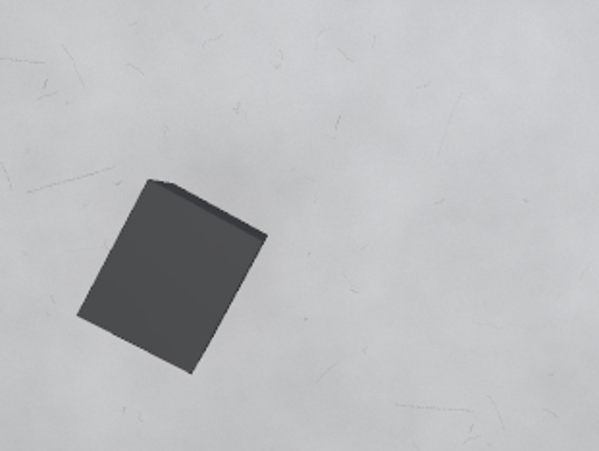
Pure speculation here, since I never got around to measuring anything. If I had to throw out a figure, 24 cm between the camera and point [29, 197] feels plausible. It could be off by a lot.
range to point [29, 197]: 27 cm.
